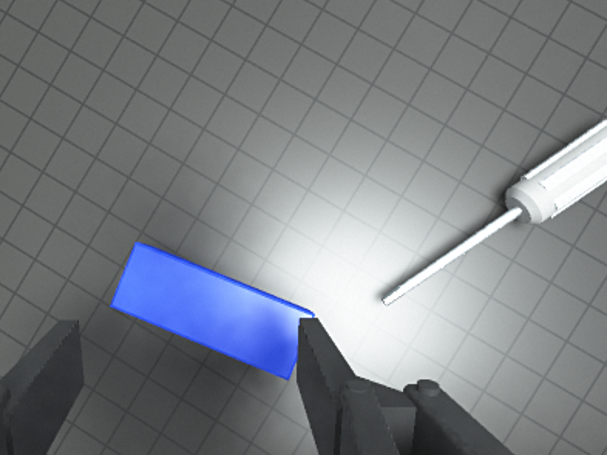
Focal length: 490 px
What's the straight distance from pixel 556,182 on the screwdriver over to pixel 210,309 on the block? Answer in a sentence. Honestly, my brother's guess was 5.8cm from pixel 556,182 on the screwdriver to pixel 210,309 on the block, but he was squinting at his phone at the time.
The vector from pixel 556,182 on the screwdriver to pixel 210,309 on the block has a length of 16.2cm.
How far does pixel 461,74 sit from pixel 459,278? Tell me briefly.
The Euclidean distance from pixel 459,278 to pixel 461,74 measures 10cm.
